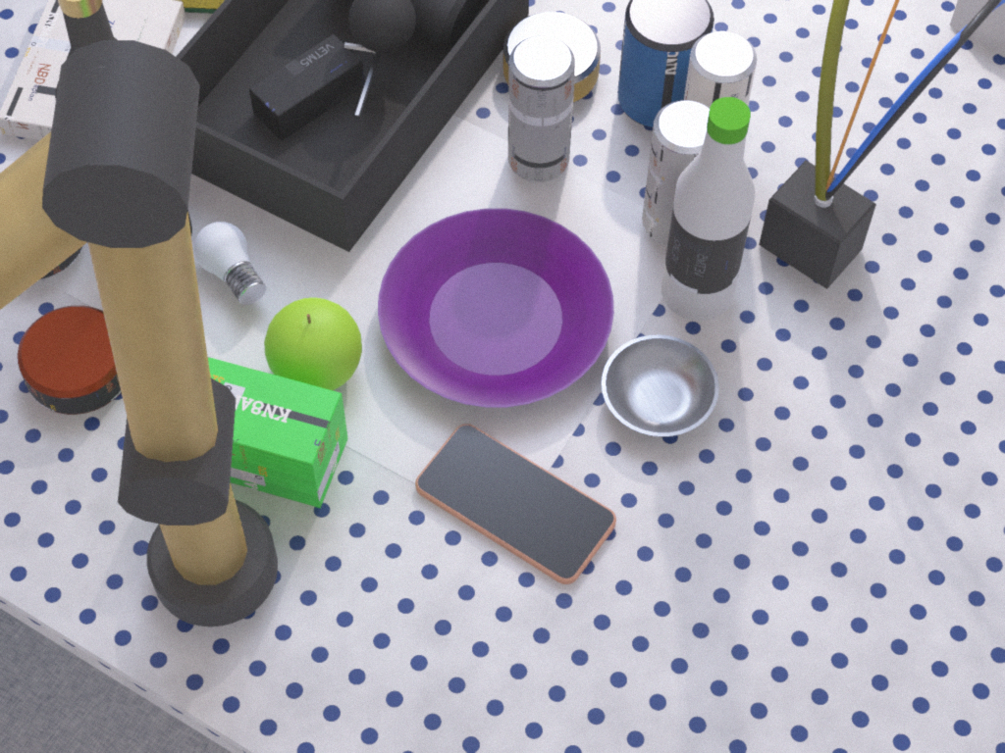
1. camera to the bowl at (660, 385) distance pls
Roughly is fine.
1.4 m
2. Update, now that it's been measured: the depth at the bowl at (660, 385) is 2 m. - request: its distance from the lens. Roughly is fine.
2 m
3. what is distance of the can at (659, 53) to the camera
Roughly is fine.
2.1 m
